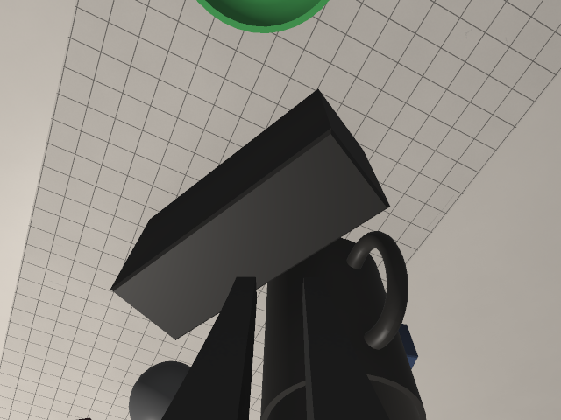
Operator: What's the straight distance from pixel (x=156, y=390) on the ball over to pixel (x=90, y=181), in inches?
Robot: Around 6.1 inches
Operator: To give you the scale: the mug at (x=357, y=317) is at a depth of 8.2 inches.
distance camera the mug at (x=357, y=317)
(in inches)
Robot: 8.2 inches
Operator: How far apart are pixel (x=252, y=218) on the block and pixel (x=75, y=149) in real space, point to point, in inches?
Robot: Around 5.2 inches
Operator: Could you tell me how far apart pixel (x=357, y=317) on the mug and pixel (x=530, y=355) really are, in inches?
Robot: Around 8.4 inches
